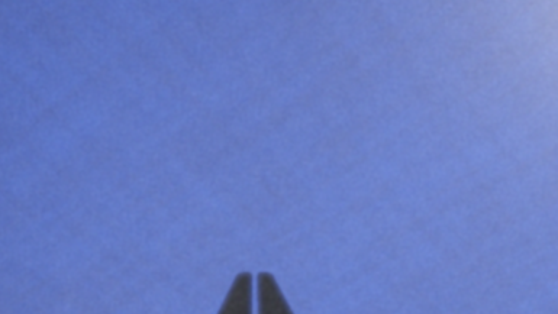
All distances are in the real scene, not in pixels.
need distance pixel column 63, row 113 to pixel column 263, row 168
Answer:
6.5 cm.
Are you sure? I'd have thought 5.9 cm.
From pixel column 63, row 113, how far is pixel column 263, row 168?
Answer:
6.5 cm.
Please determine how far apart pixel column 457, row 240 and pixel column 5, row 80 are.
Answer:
15.9 cm.
